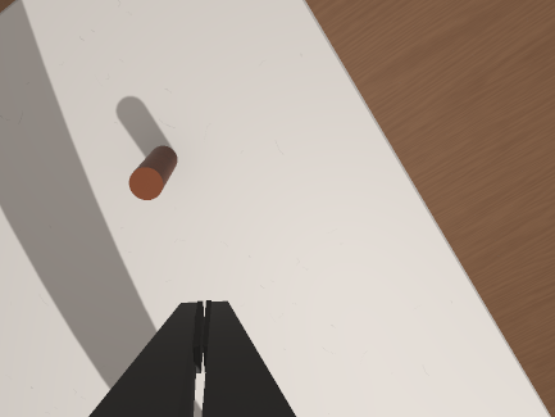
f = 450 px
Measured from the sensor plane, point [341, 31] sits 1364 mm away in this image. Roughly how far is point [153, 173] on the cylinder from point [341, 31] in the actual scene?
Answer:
1201 mm
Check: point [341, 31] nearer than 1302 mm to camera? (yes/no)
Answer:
No.
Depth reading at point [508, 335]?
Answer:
The camera is 1768 mm from point [508, 335].
